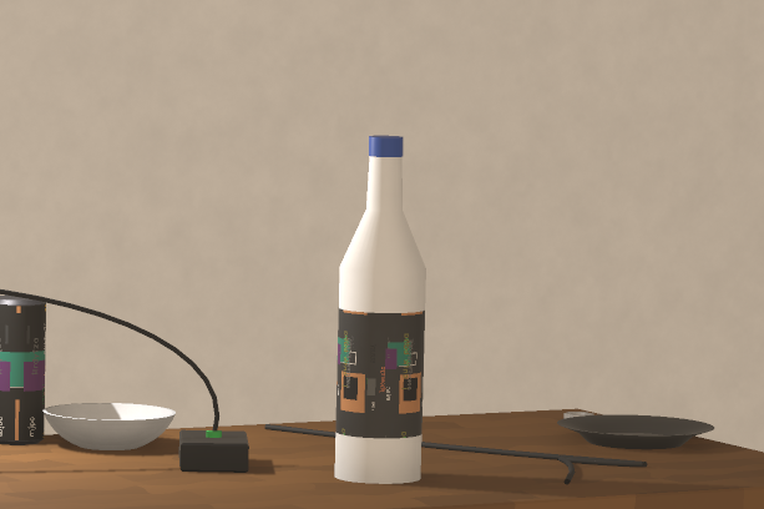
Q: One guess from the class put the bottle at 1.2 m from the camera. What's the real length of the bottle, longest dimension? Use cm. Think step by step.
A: Distance from the camera ~ 364.3 cm
Edges: (377, 483), (386, 136)
Span in the image = sqrt((386 - 377)**2 + (483 - 136)**2) = 347 px
Focal length ~ 4170 px
True span = distance from the camera * span in the image / focal length = 364.3 * 347 / 4170 = 30.3 cm
